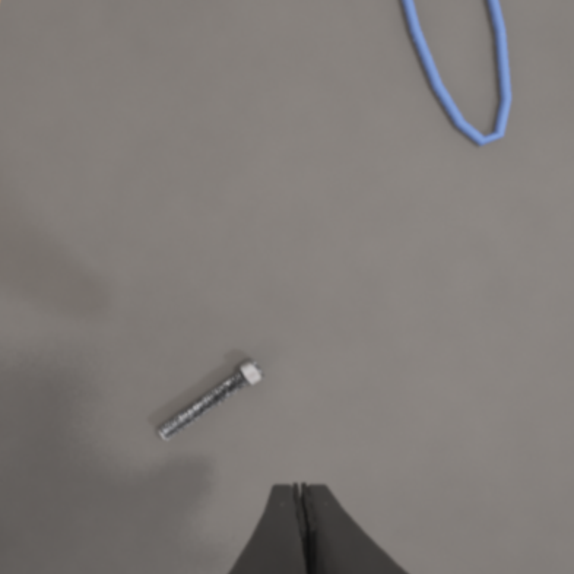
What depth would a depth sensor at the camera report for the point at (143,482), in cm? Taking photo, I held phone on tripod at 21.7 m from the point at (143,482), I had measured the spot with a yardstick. About 21.7 centimeters, going by the photo. Is 21.7 m a typo?
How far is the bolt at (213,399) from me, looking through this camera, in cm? about 20.6 centimeters
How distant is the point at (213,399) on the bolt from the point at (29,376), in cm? about 7.2 centimeters
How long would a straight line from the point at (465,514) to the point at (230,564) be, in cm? about 9 centimeters
